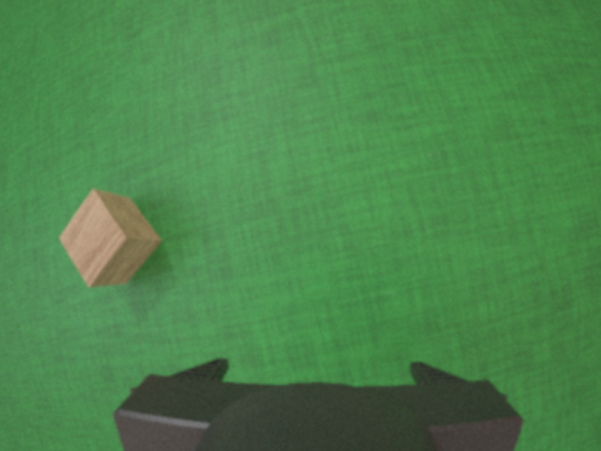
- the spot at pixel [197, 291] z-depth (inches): 9.3
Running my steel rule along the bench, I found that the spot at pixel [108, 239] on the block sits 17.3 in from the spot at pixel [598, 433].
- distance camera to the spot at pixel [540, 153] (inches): 8.9
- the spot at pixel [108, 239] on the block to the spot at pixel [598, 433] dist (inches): 17.3
